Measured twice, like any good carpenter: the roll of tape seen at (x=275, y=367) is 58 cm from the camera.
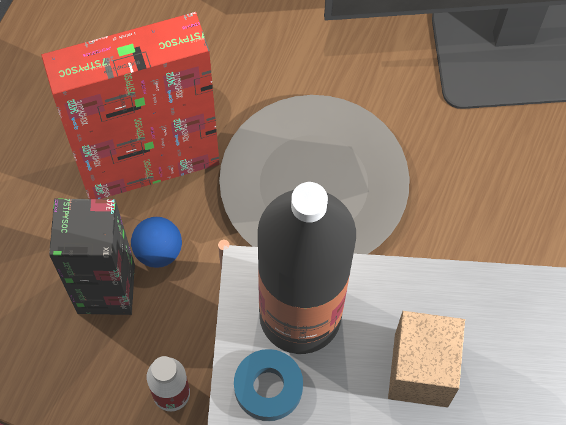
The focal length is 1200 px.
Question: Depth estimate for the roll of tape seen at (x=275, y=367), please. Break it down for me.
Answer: Distance ~ 58.0 cm (your figure)
There's nothing to calculate: the depth is 58.0 cm.
